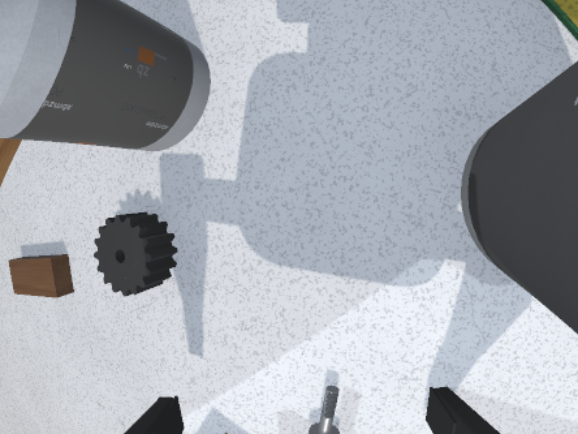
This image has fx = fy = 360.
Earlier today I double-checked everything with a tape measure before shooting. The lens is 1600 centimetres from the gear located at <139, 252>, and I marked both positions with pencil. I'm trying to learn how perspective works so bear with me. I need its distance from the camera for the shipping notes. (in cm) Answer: About 14.6 centimetres, going by the photo. Is 1600 centimetres a typo?
